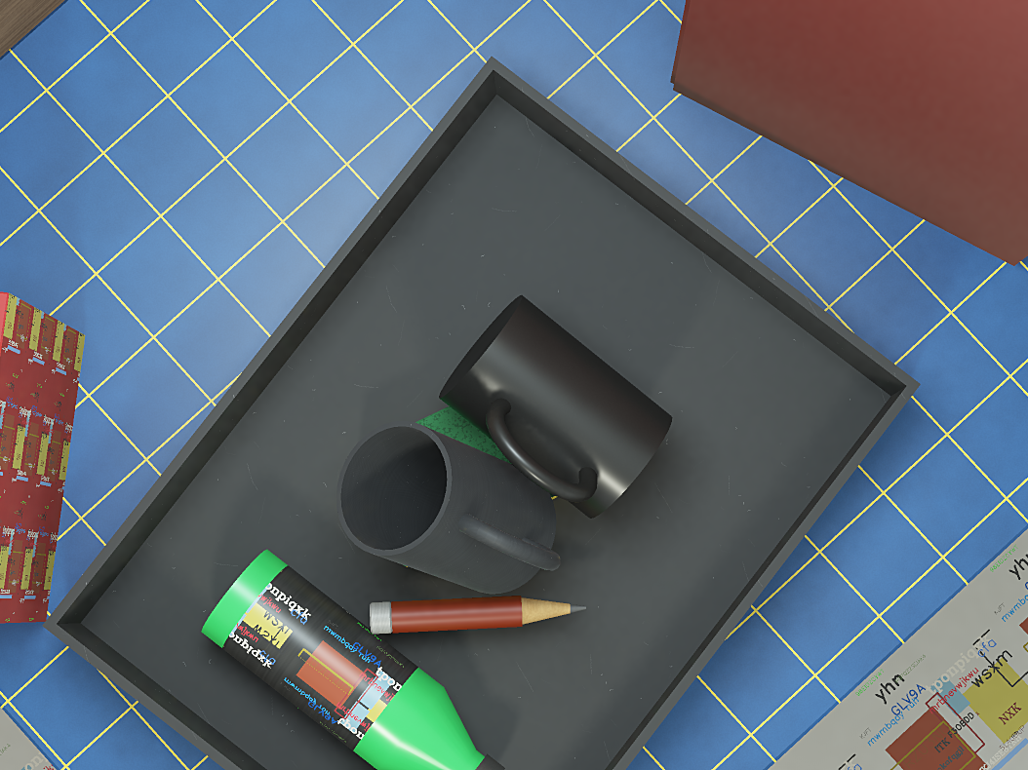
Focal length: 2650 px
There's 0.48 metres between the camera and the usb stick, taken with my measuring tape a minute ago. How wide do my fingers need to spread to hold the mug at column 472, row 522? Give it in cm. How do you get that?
Depth ≈ 139.9 cm
Edges: (430, 573), (475, 448)
Size in pixels = sqrt((475 - 430)^2 + (573 - 448)^2) = 133 px
Actual size = depth * size in pixels / focal length = 139.9 * 133 / 2650 = 7.0 cm
